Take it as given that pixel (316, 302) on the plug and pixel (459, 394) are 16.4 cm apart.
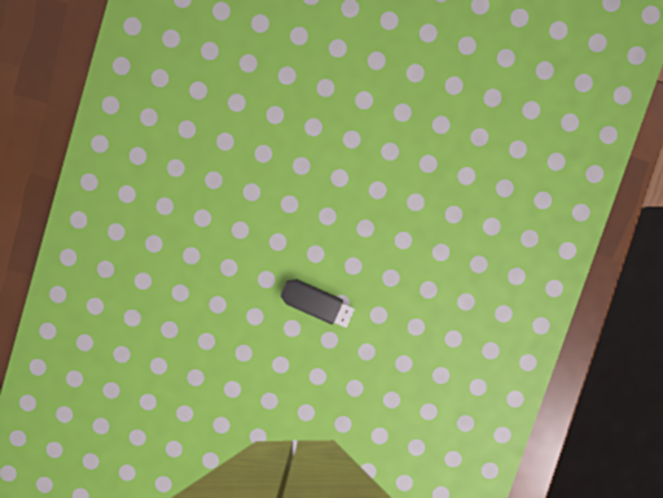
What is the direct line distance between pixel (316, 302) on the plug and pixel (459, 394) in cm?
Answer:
16.4 cm
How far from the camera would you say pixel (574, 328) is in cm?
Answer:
about 50.5 cm
